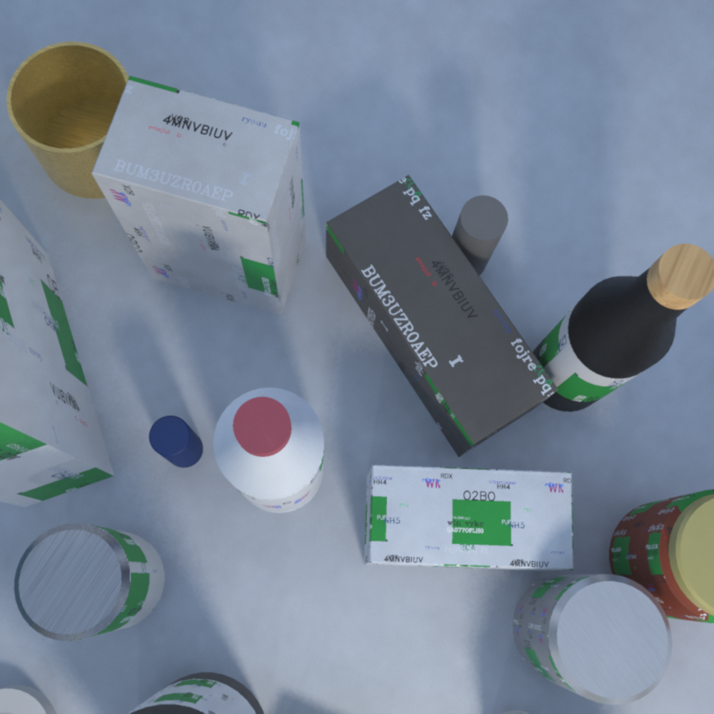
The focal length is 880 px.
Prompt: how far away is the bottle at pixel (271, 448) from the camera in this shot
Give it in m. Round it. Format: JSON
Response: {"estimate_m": 0.45}

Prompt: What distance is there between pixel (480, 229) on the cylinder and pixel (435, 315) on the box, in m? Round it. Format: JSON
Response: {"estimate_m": 0.07}

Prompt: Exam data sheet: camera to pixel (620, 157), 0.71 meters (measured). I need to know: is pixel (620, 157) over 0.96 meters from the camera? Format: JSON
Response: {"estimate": false}

